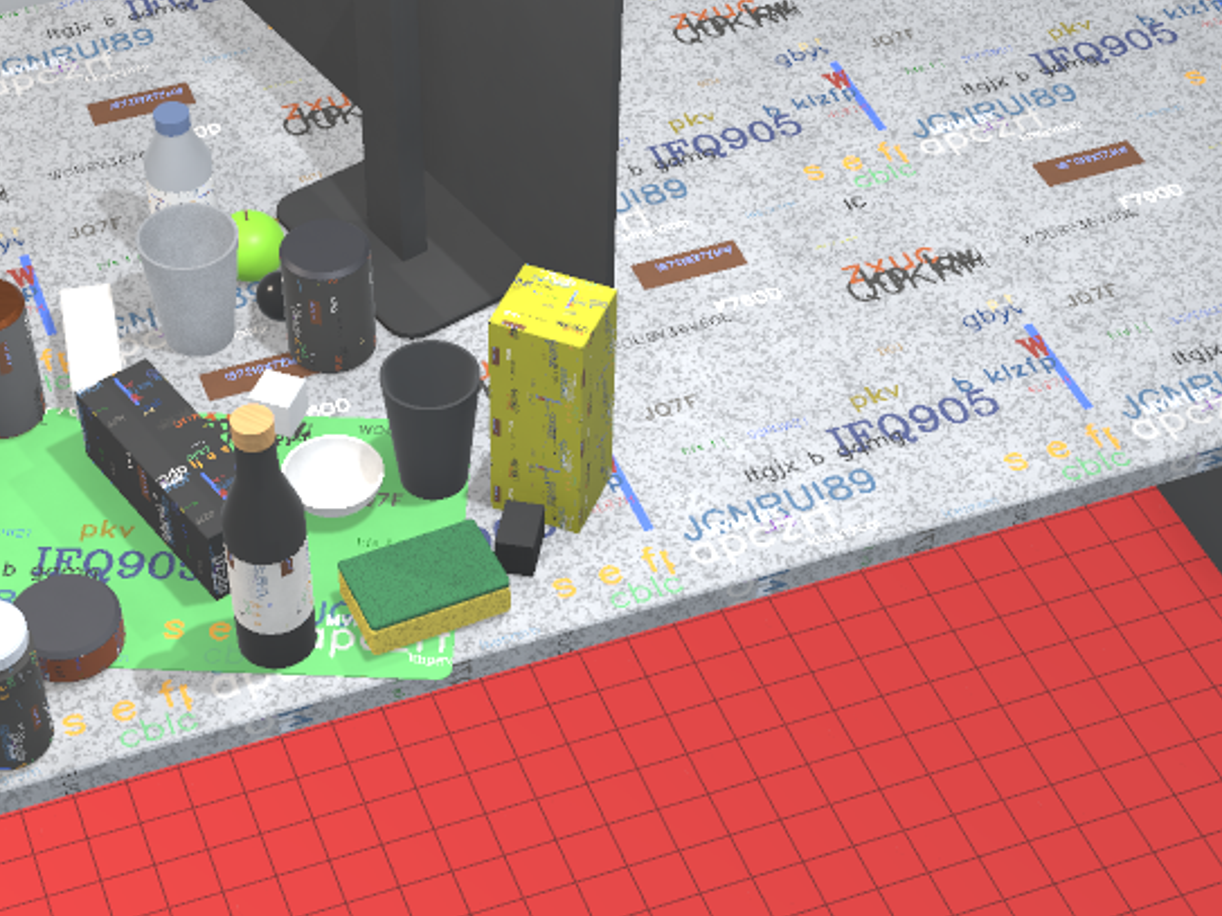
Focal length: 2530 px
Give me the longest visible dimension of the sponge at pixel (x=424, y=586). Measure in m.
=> 0.12 meters
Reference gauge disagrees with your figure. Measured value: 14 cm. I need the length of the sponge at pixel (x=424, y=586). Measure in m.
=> 0.14 meters
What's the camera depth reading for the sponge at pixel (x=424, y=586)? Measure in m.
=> 2.22 meters
